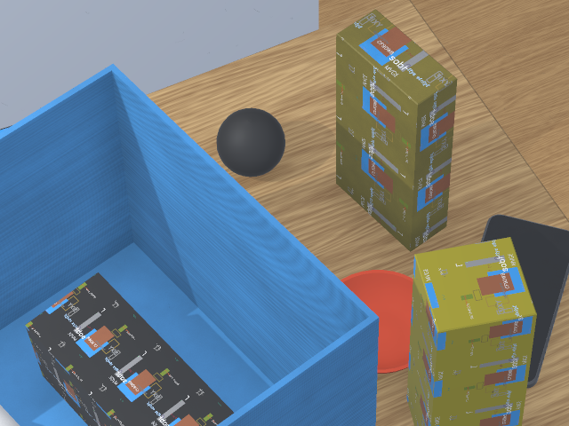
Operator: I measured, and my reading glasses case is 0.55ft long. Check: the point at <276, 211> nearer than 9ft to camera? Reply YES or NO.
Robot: YES.
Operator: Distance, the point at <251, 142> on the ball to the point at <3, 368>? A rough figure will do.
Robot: 1ft.
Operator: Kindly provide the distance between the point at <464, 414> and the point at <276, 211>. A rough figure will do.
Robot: 1ft.
